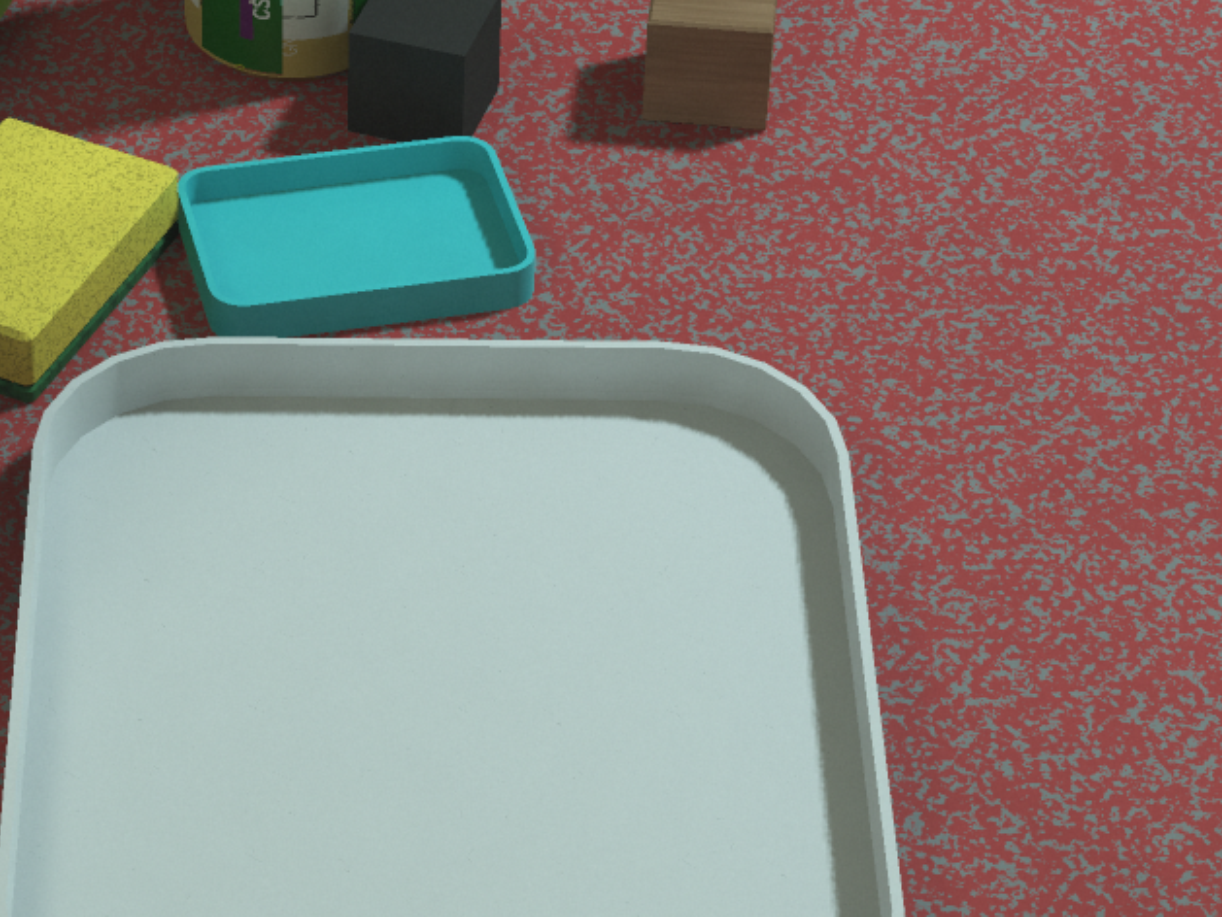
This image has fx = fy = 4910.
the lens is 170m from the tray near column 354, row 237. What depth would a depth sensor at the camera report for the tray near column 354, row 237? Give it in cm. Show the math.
170m can't be right, so I'll go by the picture.
Actual size ≈ 11.2 cm
Opposite edges: (189, 259), (520, 217)
Apparent size = √((520 − 189)² + (259 − 217)²) = 334 px
Depth = focal length × actual size ÷ apparent size = 4910 × 11.2 ÷ 334 = 164.6 cm
